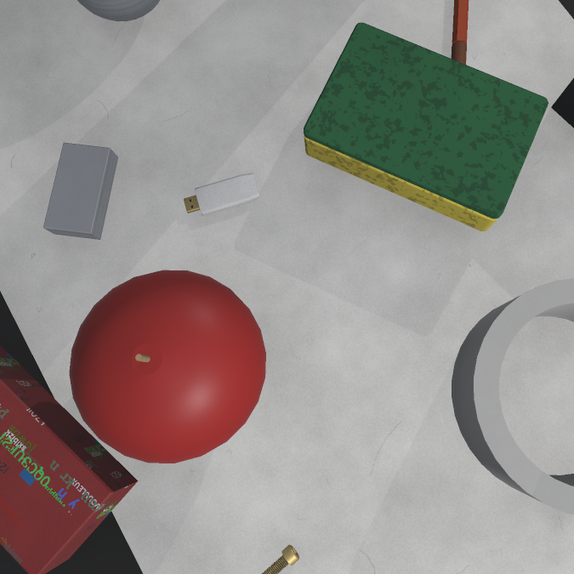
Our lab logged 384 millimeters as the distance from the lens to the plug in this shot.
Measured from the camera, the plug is 384 millimeters away.
